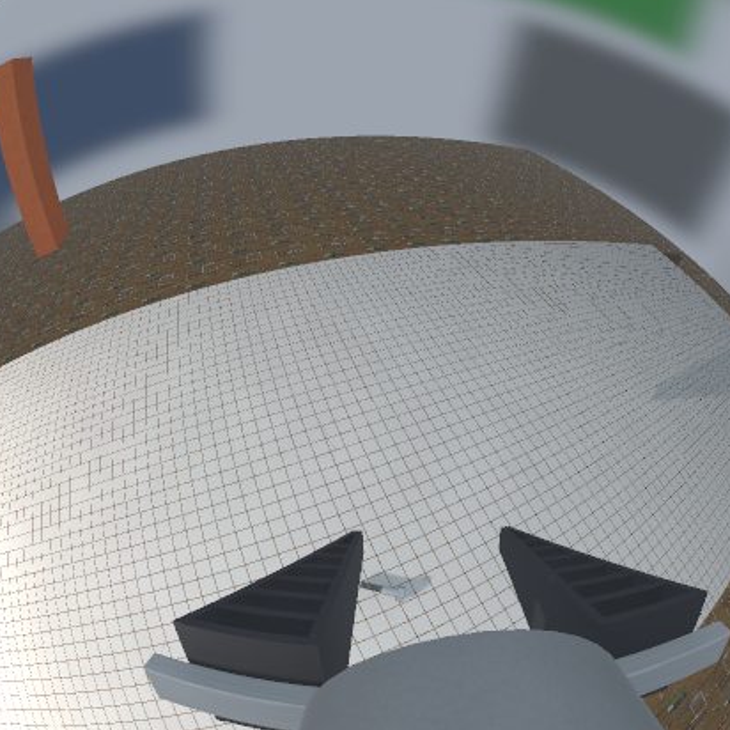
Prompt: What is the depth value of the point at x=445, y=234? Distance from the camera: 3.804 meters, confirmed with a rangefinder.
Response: Depth: 3.804 meters.

